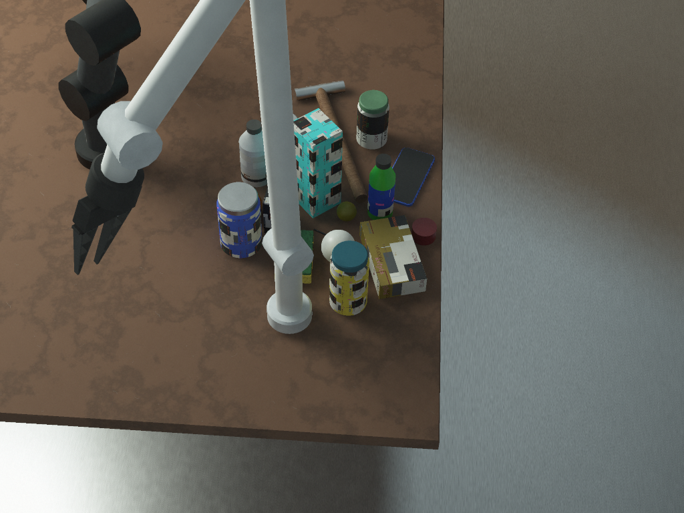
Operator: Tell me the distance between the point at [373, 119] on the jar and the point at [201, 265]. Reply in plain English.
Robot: I'd say 1.5 feet.
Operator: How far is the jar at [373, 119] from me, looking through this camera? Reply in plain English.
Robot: 7.9 feet or so.
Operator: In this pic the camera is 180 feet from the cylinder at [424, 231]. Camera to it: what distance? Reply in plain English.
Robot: That 180 feet doesn't fit this picture. I'd estimate 7.5 feet.
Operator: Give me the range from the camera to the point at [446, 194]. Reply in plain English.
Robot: 11.8 feet or so.
